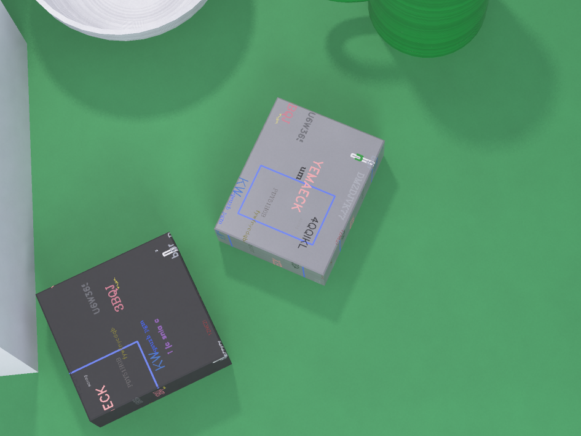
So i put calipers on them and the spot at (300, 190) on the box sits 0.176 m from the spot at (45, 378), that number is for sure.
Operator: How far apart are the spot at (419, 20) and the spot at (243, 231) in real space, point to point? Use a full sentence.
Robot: The direct distance between the spot at (419, 20) and the spot at (243, 231) works out to 0.152 m.
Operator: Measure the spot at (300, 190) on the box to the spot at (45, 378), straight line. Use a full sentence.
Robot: From the spot at (300, 190) on the box to the spot at (45, 378) it is 0.176 m.
